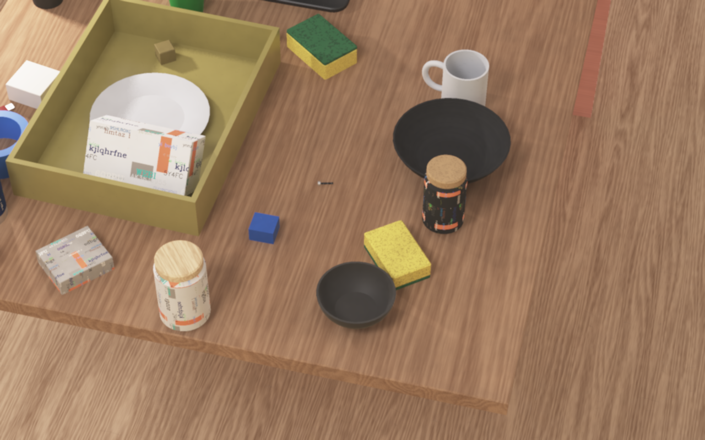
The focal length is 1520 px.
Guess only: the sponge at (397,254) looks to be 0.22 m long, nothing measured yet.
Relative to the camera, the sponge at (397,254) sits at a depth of 2.21 m.
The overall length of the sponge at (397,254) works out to 0.1 m.
